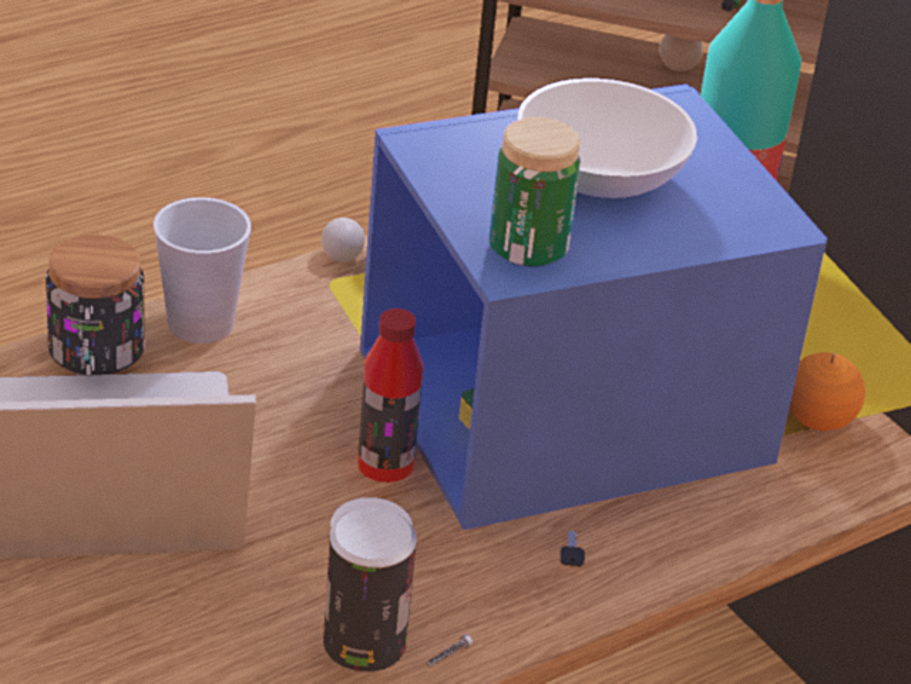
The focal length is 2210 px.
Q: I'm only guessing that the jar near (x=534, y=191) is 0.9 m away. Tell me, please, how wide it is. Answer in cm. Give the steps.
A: Depth ~ 173.2 cm
Endpoints: (495, 186), (574, 197)
Apparent size = sqrt((574 - 495)**2 + (197 - 186)**2) = 80 px
True size = depth * apparent size / focal length = 173.2 * 80 / 2210 = 6.3 cm
